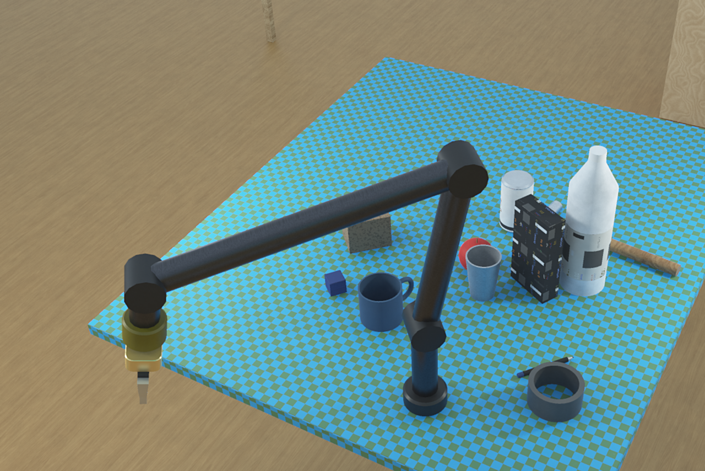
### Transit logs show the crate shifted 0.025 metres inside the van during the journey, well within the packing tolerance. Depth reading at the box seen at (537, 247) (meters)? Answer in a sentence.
Measured from the camera, the box seen at (537, 247) is 1.71 metres away.

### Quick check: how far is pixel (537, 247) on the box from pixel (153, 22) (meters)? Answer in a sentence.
From pixel (537, 247) on the box to pixel (153, 22) it is 3.74 metres.

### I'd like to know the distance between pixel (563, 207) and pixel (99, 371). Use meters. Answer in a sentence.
The segment joining pixel (563, 207) and pixel (99, 371) has a length of 1.69 metres.

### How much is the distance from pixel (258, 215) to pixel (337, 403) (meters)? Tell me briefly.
From pixel (258, 215) to pixel (337, 403) it is 0.58 metres.

